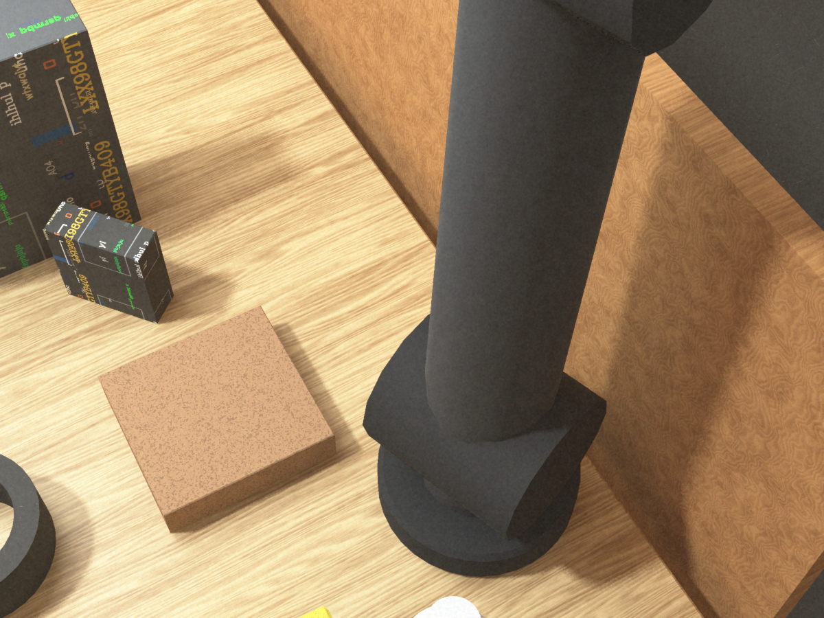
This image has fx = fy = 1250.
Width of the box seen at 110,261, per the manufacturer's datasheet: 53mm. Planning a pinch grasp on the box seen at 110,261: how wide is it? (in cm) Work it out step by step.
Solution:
Physical size: about 5.3 cm, as given
No estimate is needed, so the answer is 5.3 cm.
